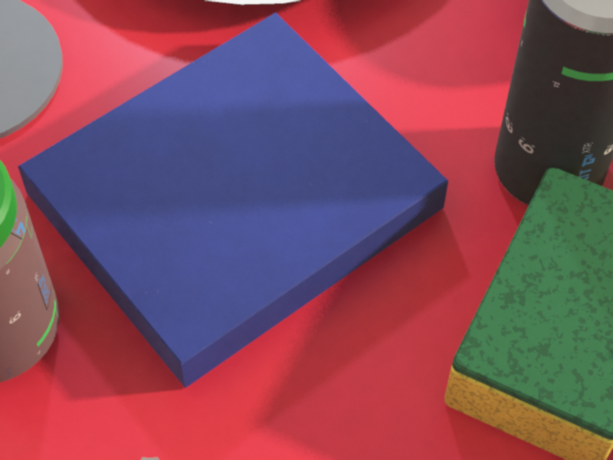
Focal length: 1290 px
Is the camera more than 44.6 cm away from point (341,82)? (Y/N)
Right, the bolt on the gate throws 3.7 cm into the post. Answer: Y
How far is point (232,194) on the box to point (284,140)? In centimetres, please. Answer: ~3.8 cm
